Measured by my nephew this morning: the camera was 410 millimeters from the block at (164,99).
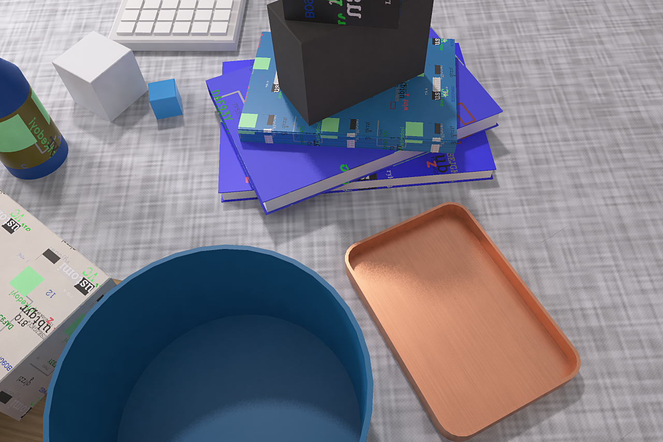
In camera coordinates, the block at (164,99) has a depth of 410 millimeters.
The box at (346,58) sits 338 millimeters from the camera.
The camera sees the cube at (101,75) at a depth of 396 millimeters.
